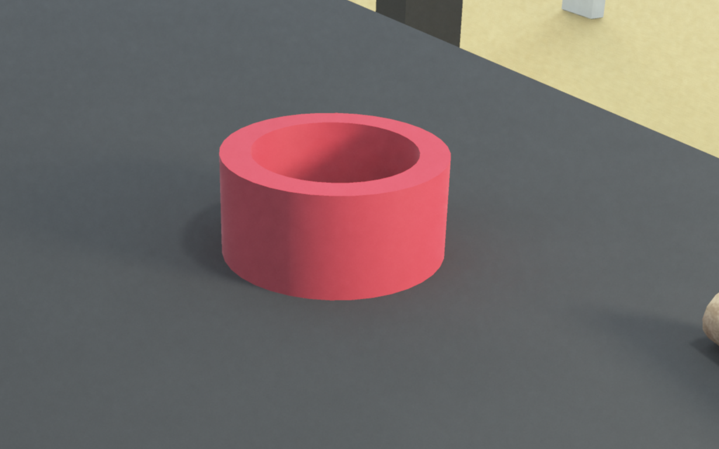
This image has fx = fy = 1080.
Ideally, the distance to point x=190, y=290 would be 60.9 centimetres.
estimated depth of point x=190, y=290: 46.1 centimetres
